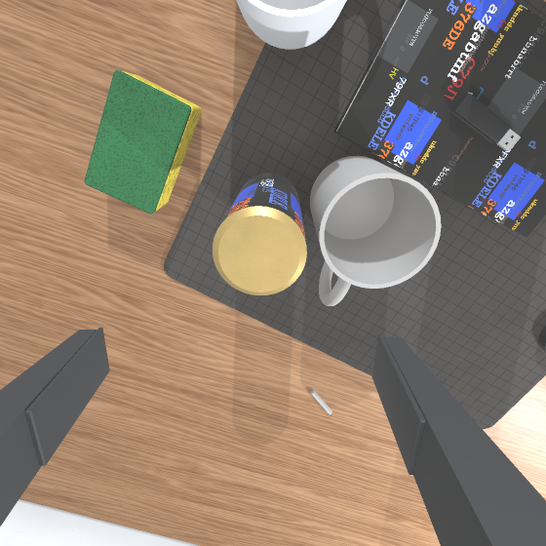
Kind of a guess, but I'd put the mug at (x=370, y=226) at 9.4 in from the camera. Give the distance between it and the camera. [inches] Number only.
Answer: 13
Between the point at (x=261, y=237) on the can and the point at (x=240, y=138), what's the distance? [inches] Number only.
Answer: 5.6
